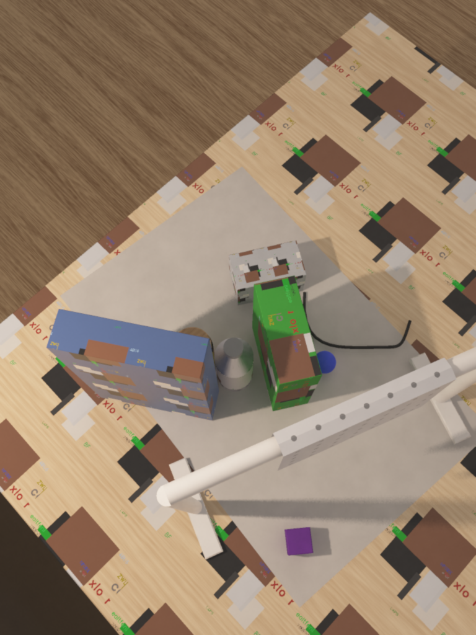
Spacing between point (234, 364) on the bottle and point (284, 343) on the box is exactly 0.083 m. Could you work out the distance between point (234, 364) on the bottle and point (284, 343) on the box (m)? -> 0.083 m
